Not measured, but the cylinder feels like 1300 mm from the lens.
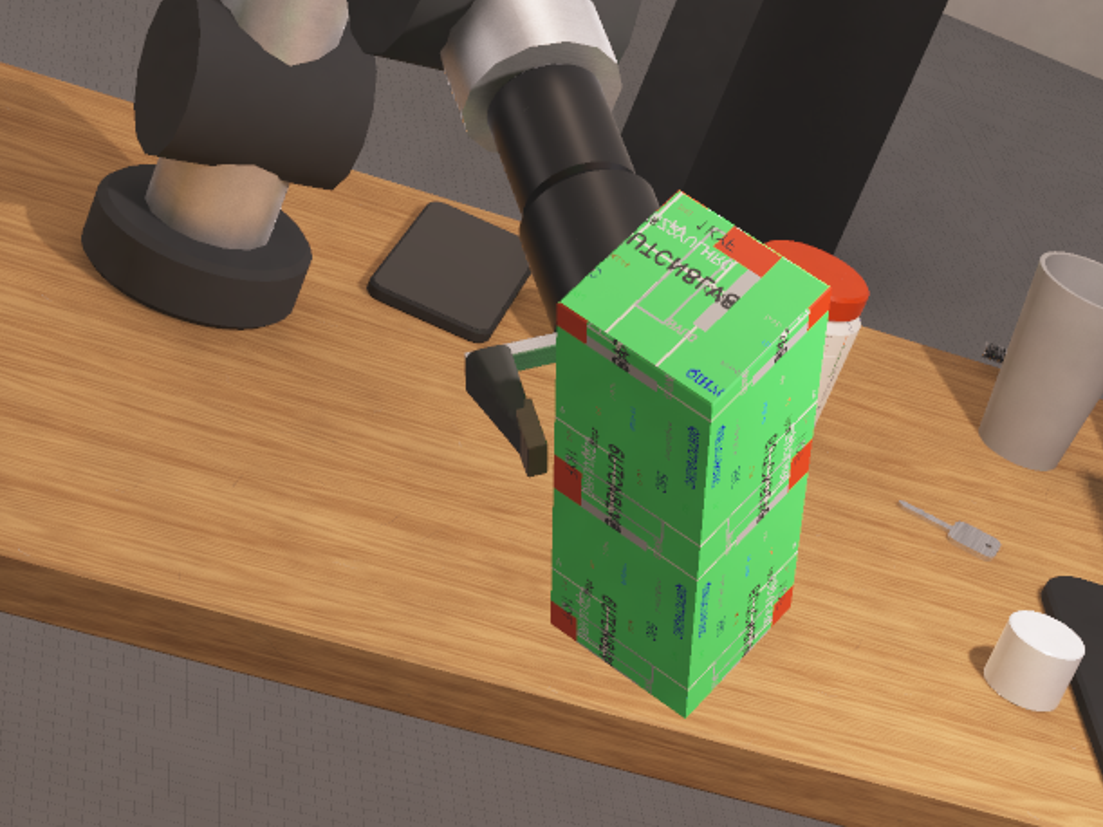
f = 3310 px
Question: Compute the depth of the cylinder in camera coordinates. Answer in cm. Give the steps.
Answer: Actual size ≈ 4.0 cm
Edge pixels: (997, 643), (1070, 679)
Size in the image = √((1070 - 997)² + (679 - 643)²) = 81 px
Depth = focal length × actual size / size in the image = 3310 × 4.0 / 81 = 163.5 cm
